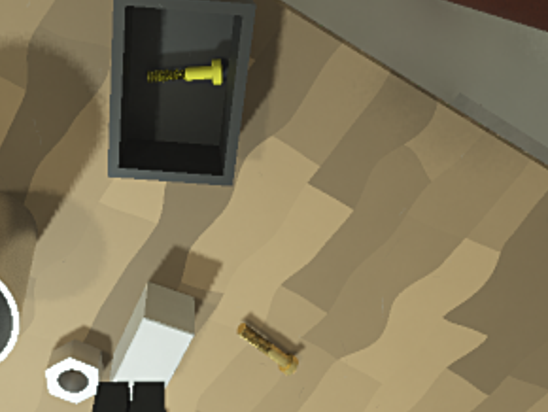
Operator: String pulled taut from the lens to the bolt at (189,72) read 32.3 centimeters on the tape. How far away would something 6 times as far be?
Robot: 193.8 centimeters
